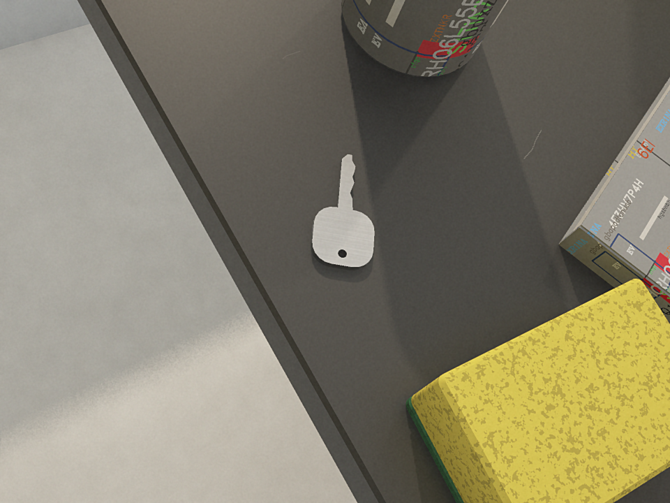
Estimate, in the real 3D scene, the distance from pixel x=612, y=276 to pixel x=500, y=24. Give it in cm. 14.9
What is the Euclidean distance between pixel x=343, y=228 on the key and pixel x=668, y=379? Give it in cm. 14.5
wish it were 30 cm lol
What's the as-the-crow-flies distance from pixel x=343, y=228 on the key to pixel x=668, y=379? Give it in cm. 14.5
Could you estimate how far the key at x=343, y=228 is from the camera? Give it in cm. 34
